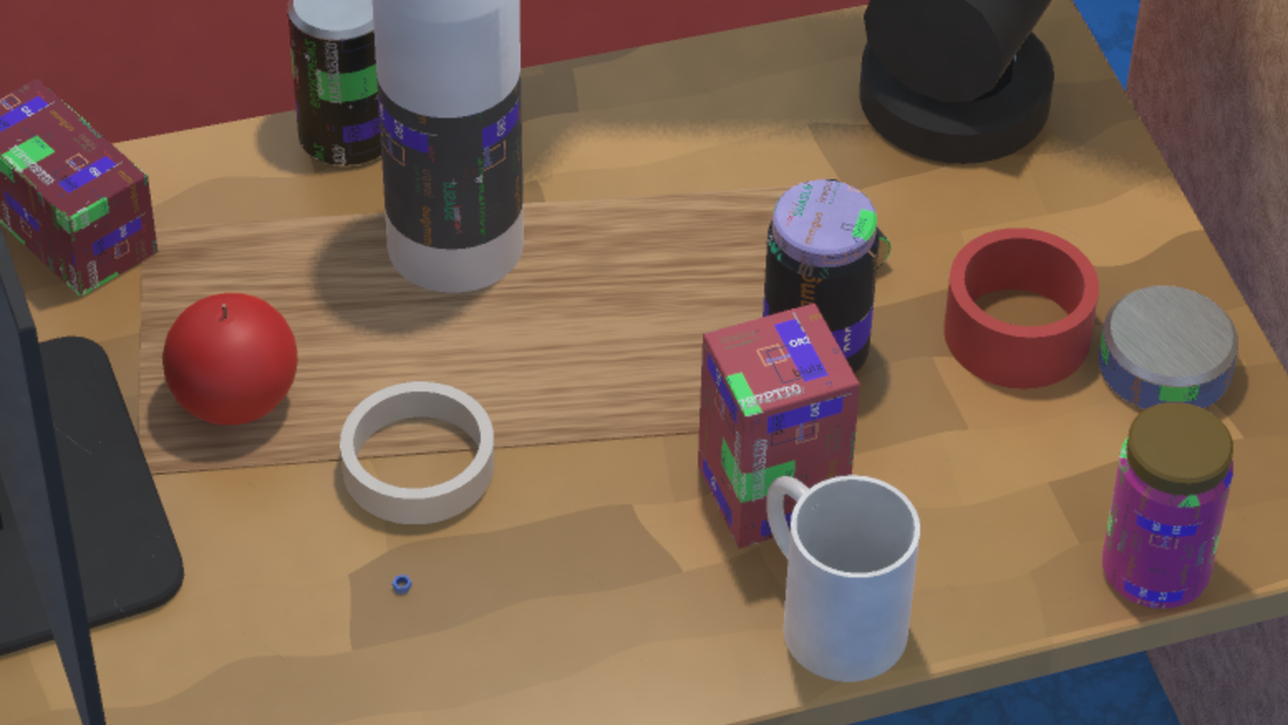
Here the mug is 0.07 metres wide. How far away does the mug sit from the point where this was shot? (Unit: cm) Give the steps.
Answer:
True size = 7.0 cm (from the question)
Endpoints: (788, 579), (914, 579)
Apparent size = 914 - 788 = 126 px
Focal length ≈ 3140 px
Distance = focal length · true size / apparent size = 3140 · 7.0 / 126 = 174.4 cm
